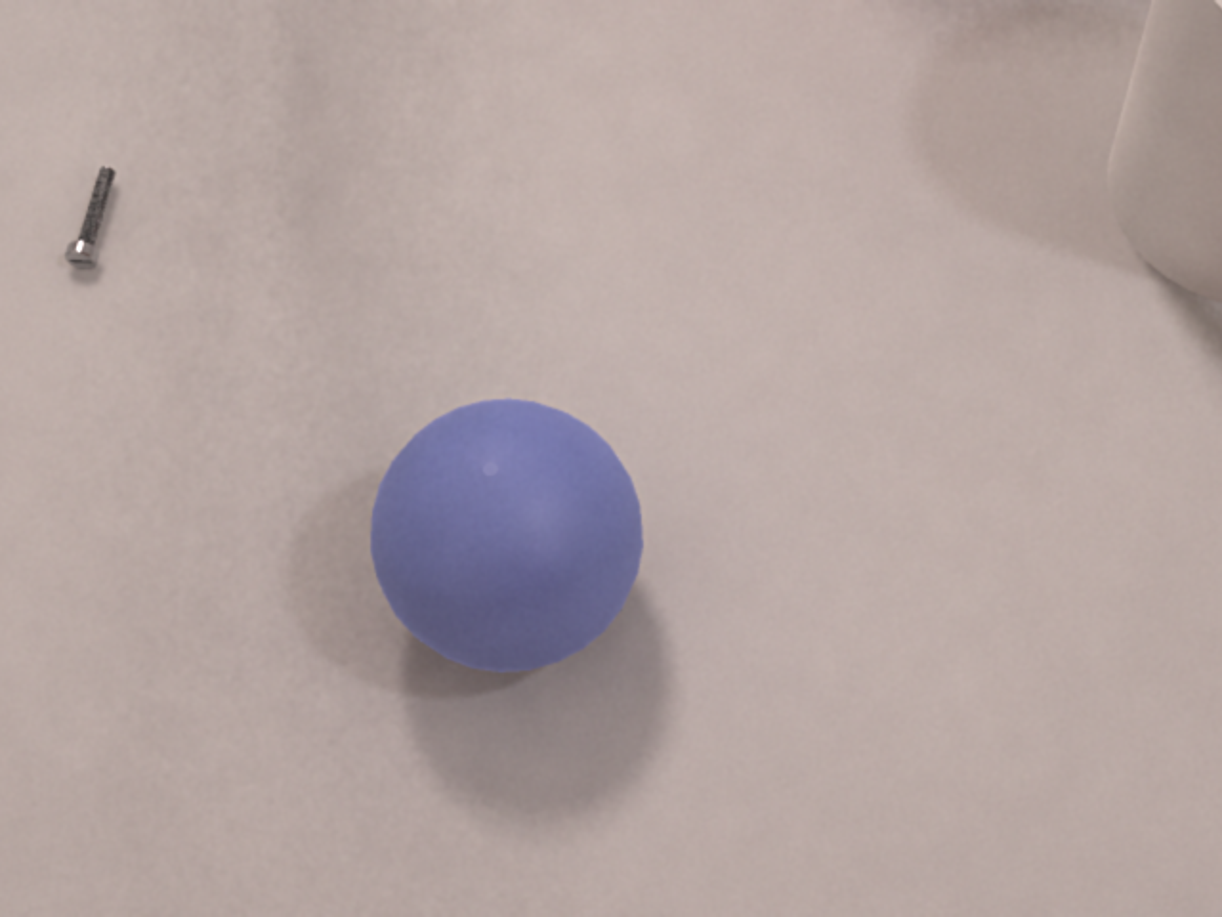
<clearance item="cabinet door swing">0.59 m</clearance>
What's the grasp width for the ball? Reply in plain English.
In reality, the ball is 0.064 m wide.

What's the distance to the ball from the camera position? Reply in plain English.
Along the camera's viewing axis, the ball is 0.416 m out.

